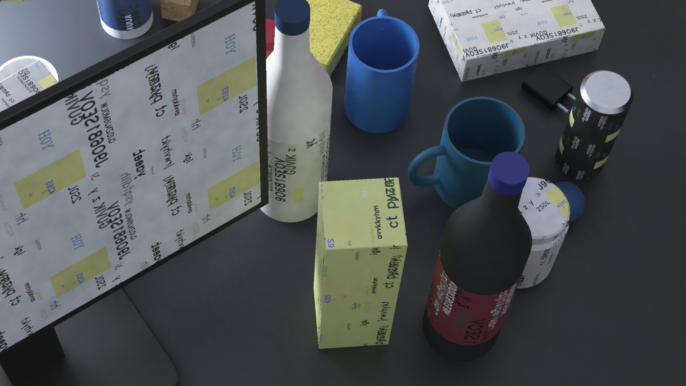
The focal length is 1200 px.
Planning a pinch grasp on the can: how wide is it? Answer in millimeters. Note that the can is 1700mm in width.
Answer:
That 1700mm doesn't fit this picture. I'd estimate 52mm.
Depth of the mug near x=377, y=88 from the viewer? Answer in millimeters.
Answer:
approximately 1235mm
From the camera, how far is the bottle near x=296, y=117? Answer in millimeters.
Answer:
approximately 1082mm
